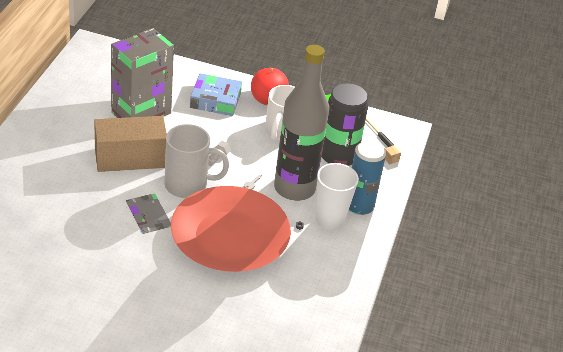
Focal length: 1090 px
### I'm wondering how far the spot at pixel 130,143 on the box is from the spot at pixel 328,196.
Around 0.36 metres

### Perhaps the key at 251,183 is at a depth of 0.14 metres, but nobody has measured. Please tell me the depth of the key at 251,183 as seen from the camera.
Around 1.95 metres

